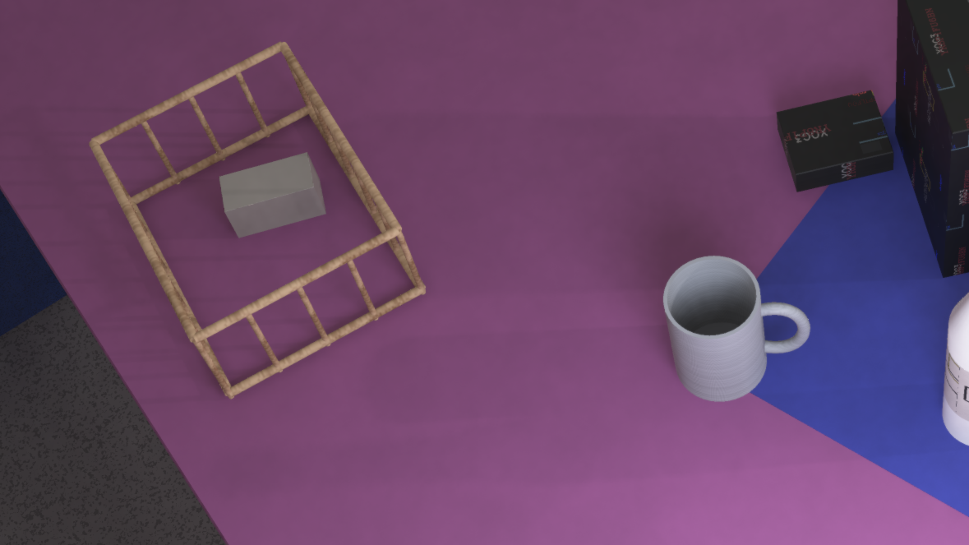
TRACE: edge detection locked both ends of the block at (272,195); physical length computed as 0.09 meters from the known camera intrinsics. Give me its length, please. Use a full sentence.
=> The span of the block at (272,195) along its longest direction is 0.09 meters.
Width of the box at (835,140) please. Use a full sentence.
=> The true width of the box at (835,140) is 0.09 meters.
